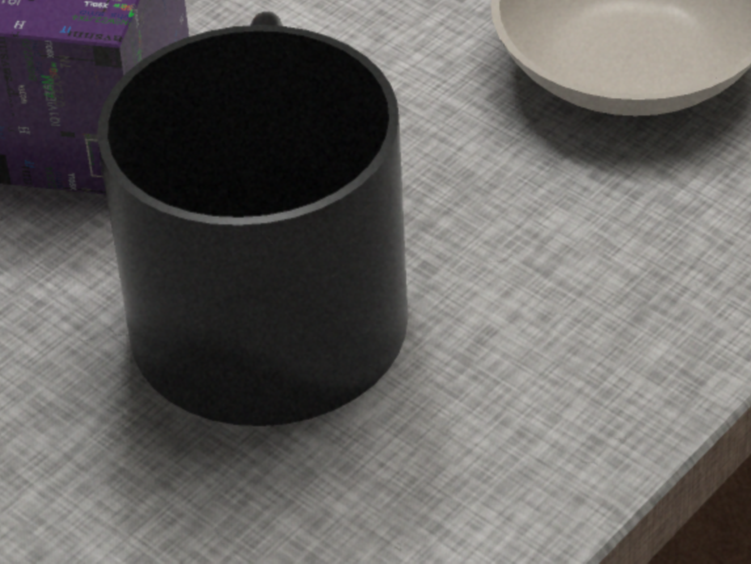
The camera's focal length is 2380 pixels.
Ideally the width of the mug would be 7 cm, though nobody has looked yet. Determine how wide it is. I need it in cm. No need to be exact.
9 cm

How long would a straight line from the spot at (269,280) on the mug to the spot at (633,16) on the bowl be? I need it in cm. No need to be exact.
24 cm

